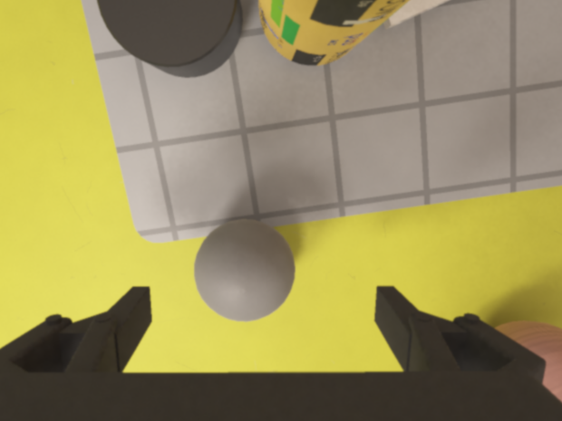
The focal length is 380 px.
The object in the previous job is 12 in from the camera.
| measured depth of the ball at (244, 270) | 6 in |
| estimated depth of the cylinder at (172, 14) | 6 in |
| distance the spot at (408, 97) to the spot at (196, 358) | 8 in |
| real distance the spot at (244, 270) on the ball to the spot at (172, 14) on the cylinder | 4 in |
